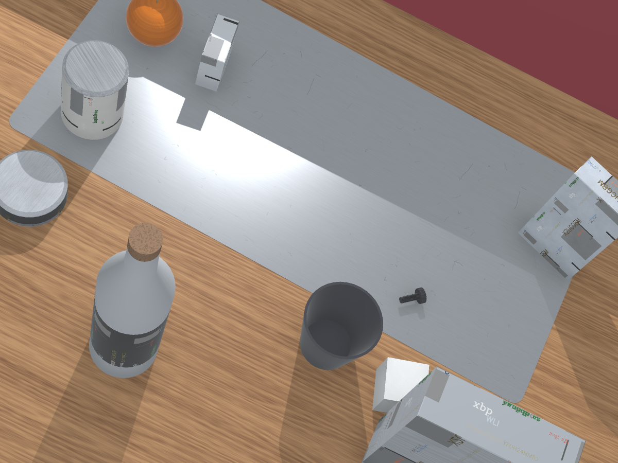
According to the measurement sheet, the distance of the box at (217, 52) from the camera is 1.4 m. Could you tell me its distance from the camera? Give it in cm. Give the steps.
Depth ≈ 140.0 cm (given)
Answer: 140.0 cm
